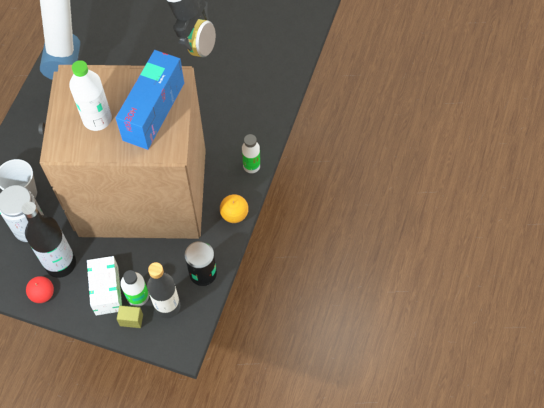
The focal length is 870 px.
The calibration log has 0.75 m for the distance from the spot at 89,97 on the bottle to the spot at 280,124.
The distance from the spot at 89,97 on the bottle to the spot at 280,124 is 0.75 m.
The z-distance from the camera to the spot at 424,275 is 3.16 m.
